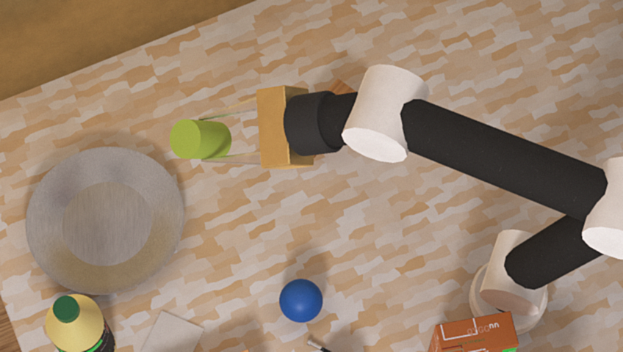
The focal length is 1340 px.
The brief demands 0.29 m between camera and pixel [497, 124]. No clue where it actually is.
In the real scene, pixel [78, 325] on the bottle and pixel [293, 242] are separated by 0.33 m, point to point.
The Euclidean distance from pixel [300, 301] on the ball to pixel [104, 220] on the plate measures 0.3 m.
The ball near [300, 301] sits 1.7 m from the camera.
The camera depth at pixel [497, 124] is 1.85 m.
